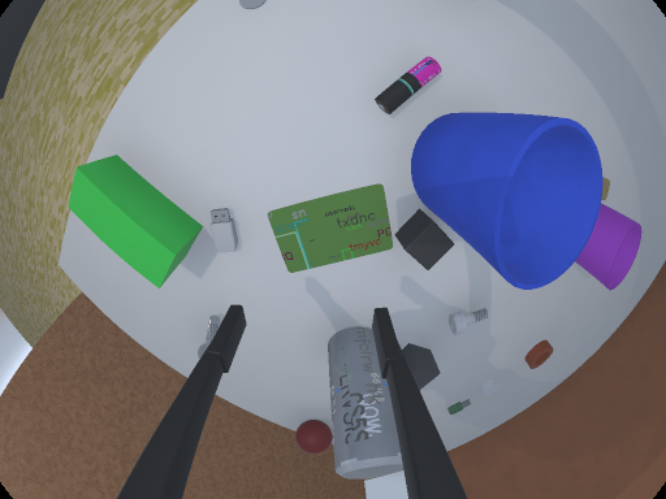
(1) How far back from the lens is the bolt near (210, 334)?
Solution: Roughly 21 centimeters from the viewpoint.
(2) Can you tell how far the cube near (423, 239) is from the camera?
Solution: Looks like 16 centimeters.
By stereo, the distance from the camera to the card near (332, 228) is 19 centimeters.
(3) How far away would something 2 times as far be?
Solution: That comes to 38 centimeters.
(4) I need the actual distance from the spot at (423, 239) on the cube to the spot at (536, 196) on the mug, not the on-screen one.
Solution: 9 centimeters
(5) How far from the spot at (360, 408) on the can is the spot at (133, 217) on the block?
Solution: It comes to 20 centimeters.
